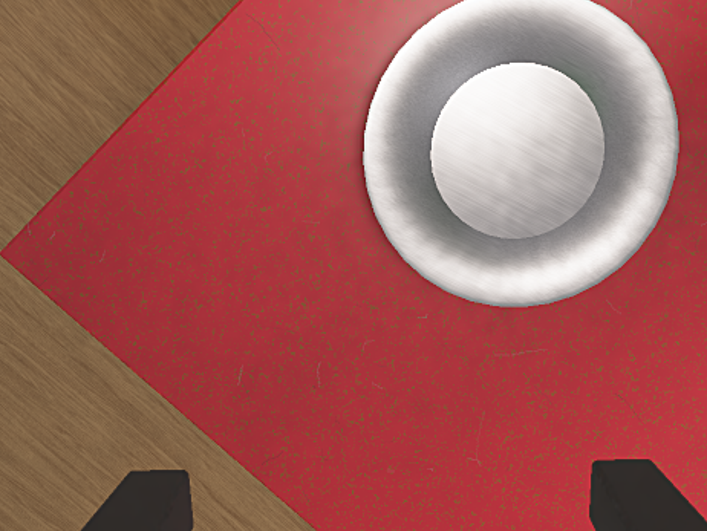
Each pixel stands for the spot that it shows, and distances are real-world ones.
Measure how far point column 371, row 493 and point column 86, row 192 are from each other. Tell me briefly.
Looks like 9.6 inches.
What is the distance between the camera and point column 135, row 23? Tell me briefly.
Around 49.1 inches.
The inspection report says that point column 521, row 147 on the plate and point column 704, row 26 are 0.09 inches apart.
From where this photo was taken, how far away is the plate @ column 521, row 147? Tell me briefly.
Maybe 15.7 inches.
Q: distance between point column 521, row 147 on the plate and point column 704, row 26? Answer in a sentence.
Roughly 4.7 inches. The 0.09 inches figure must have the wrong number or unit.
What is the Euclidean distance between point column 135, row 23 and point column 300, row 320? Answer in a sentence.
They're about 39 inches apart.
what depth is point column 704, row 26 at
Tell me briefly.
Around 15.2 inches.
